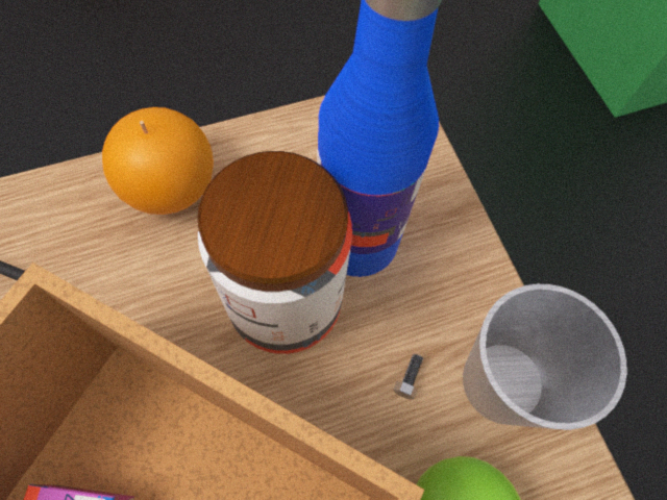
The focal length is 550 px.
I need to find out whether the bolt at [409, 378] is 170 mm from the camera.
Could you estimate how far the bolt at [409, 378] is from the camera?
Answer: roughly 349 mm
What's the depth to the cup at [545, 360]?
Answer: roughly 349 mm
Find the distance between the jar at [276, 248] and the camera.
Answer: roughly 252 mm
